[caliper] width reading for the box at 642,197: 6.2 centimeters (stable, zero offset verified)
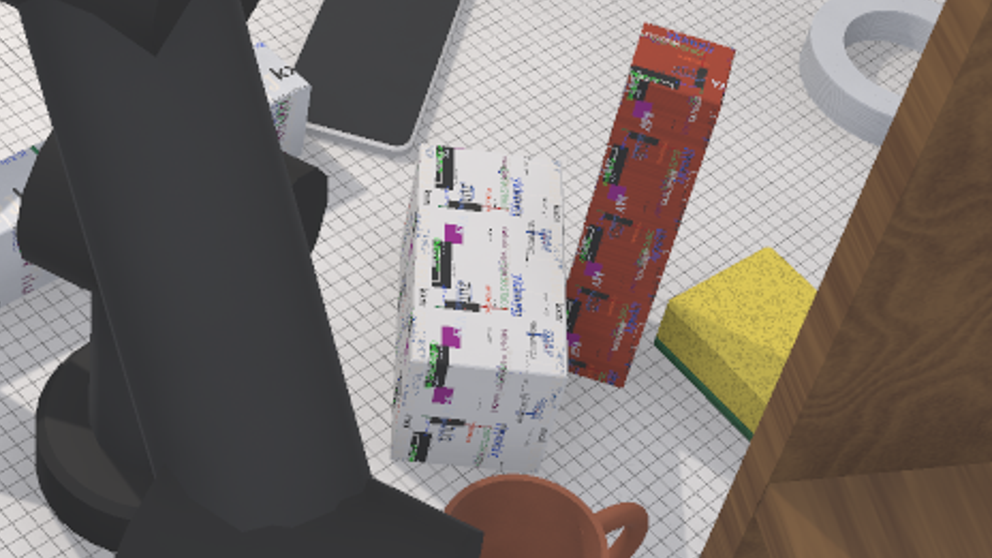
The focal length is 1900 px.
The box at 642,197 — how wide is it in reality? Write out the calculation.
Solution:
Real size = 6.2 cm (given)
So the width is 6.2 cm.
